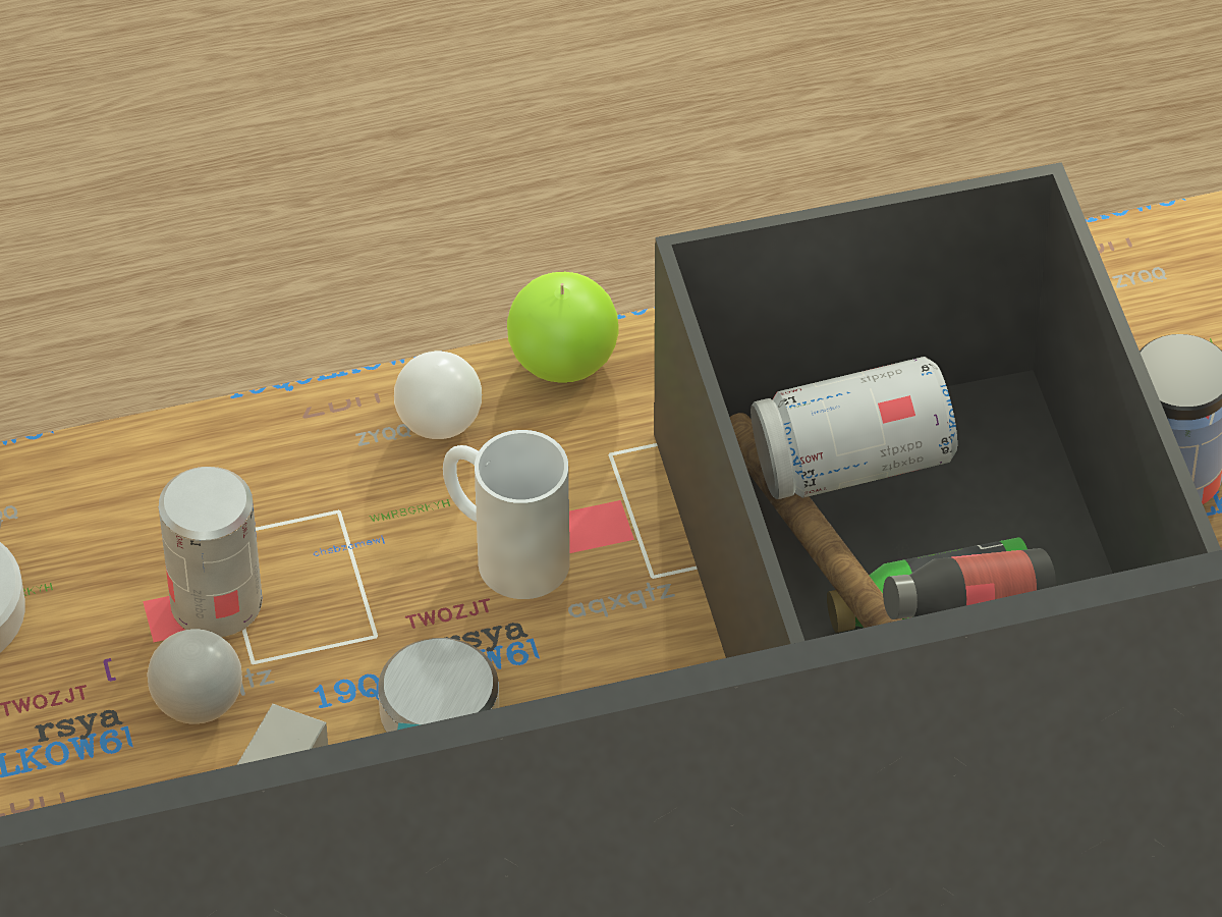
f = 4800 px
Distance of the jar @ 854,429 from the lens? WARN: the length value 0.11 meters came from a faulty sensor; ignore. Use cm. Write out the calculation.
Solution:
True size ≈ 14.1 cm
Endpoints: (758, 452), (951, 405)
Apparent size = sqrt((951 - 758)^2 + (452 - 405)^2) = 199 px
Distance = focal length * true size / apparent size = 4800 * 14.1 / 199 = 340.1 cm
